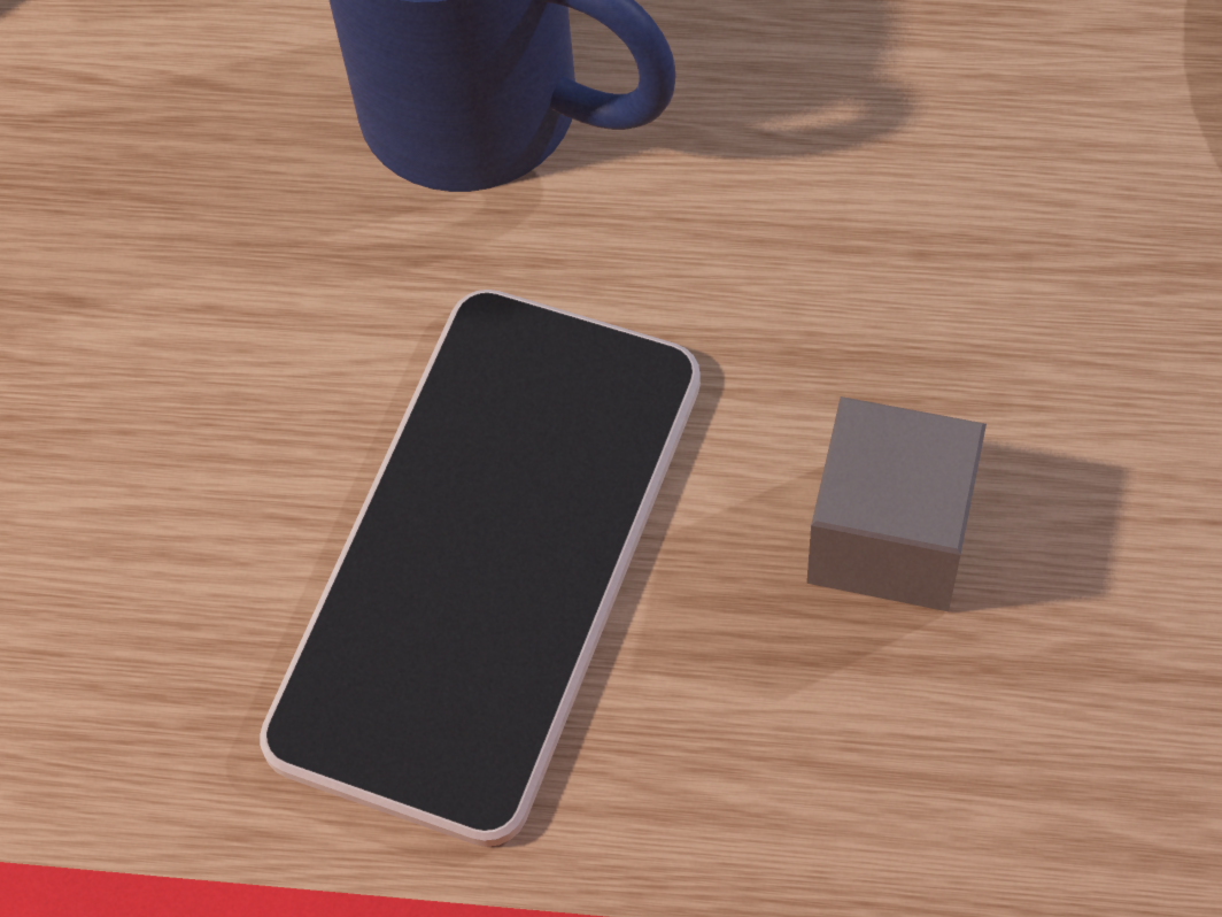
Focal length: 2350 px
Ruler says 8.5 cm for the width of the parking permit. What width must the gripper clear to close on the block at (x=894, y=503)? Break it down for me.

Depth ≈ 58.7 cm
Edge pixels: (820, 488), (967, 517)
Size in the image = sqrt((967 - 820)^2 + (517 - 488)^2) = 150 px
Physical size = depth * size in the image / focal length = 58.7 * 150 / 2350 = 3.7 cm
